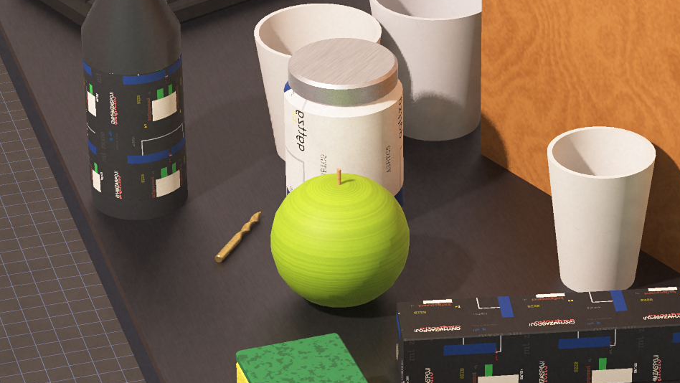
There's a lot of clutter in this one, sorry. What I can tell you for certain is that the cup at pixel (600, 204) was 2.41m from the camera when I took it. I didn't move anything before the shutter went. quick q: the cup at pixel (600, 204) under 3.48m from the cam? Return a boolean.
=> True
